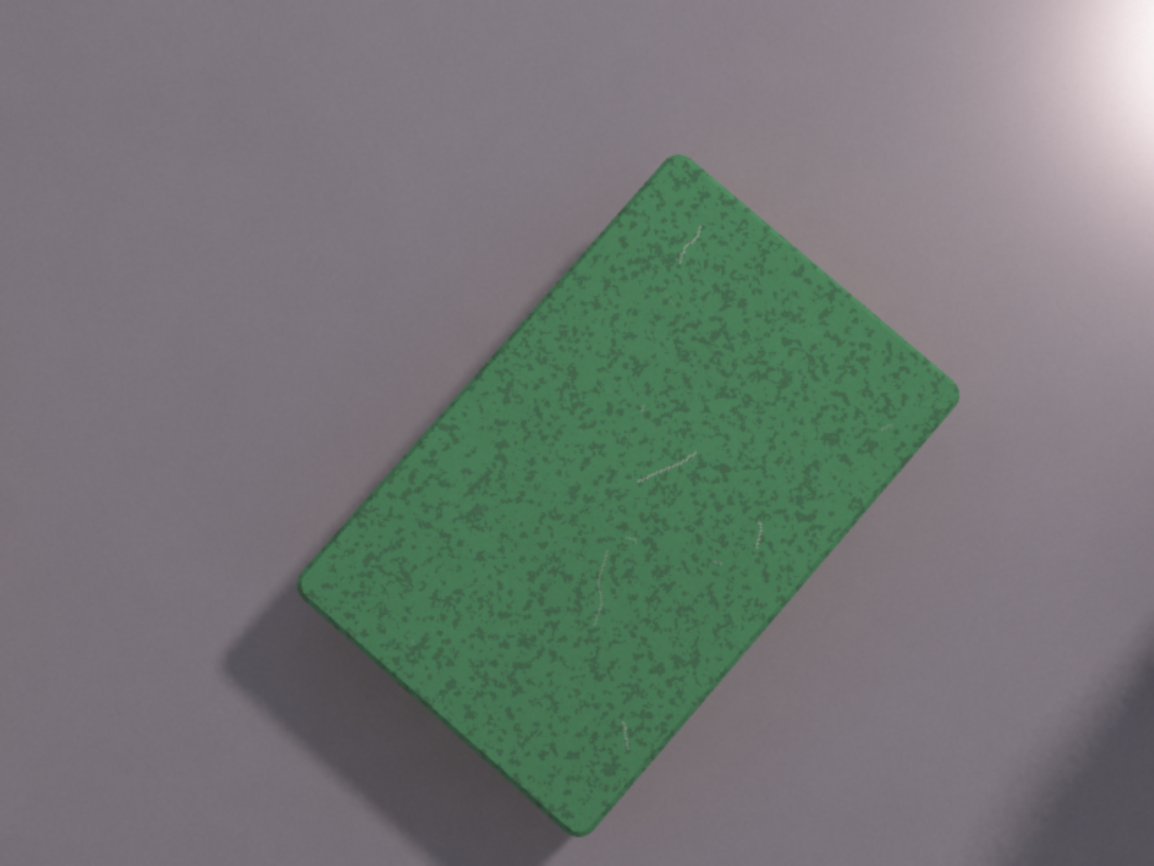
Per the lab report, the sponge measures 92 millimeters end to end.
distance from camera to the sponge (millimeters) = 298
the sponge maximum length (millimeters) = 92
